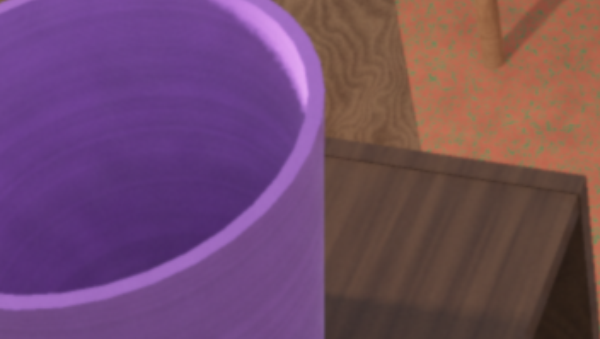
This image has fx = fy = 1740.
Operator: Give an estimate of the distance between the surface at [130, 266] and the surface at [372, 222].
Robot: Looks like 0.055 metres.
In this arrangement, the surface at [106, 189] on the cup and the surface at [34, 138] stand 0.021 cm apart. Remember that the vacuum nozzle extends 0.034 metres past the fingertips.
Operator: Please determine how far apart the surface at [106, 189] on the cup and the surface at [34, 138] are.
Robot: About 0.021 metres, going by the photo. Is 0.021 cm a typo?
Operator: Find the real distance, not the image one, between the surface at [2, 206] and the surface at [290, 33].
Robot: It's about 0.076 metres.
